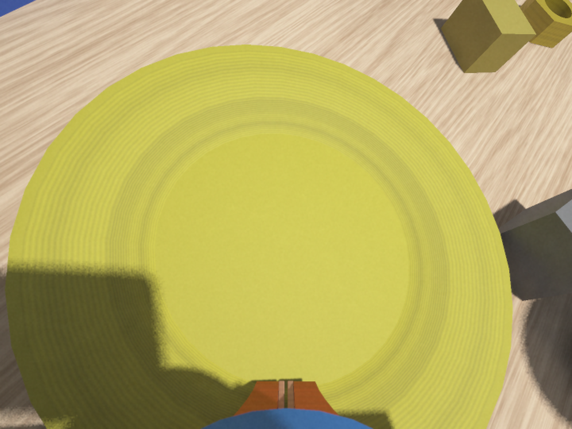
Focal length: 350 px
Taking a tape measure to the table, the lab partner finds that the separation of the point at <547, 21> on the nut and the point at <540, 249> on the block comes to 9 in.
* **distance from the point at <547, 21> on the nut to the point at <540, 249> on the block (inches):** 9
